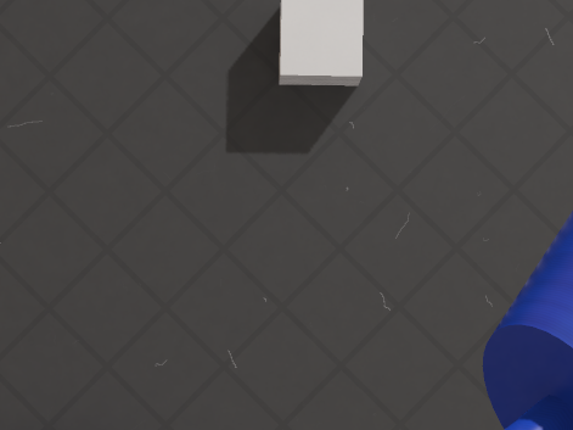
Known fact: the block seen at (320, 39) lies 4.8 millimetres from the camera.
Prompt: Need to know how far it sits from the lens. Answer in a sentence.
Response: I think there's been a mix-up: it looks like 860 millimetres, not 4.8 millimetres.

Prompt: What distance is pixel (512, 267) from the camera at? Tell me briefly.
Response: Somewhere near 887 millimetres.

